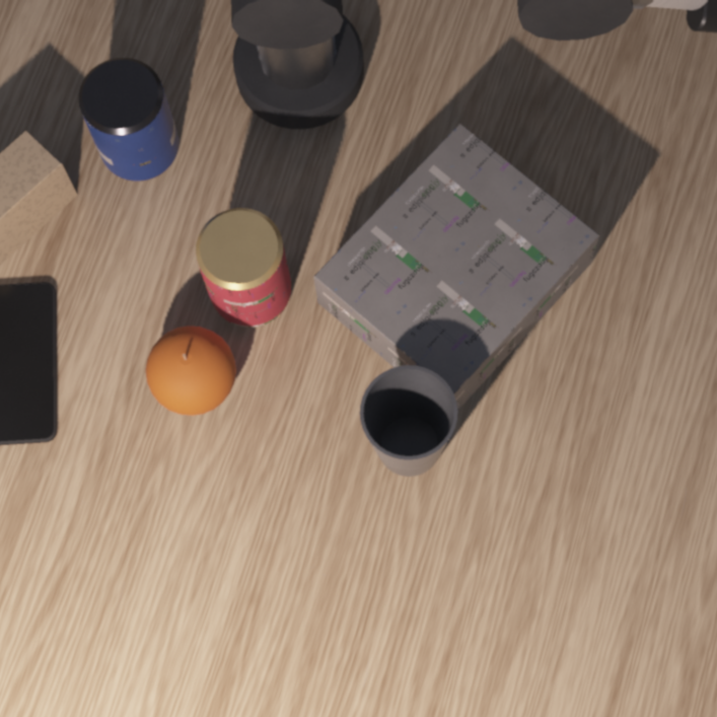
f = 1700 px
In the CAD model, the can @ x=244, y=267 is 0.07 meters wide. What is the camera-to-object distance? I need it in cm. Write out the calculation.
Real size = 7.0 cm (your figure)
Edges: (203, 281), (284, 254)
Size in pixels = sqrt((284 - 203)^2 + (281 - 254)^2) = 85 px
Distance from the camera = focal length * real size / size in pixels = 1700 * 7.0 / 85 = 140.0 cm
